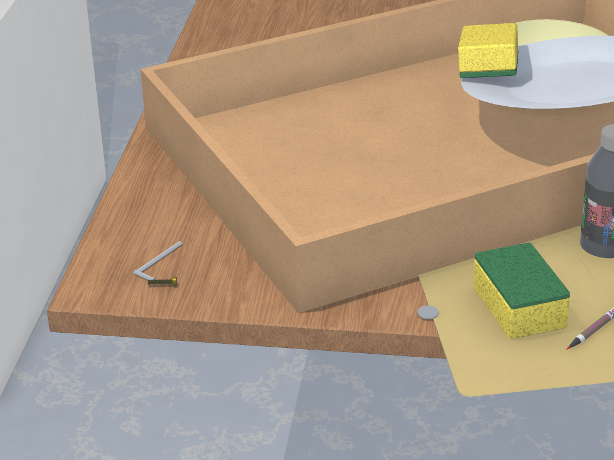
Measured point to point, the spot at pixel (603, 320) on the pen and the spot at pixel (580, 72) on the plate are 0.39m apart.
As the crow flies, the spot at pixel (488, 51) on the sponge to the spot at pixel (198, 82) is 0.33m.
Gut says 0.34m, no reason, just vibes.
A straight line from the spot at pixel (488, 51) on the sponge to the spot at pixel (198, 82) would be 0.33m long.
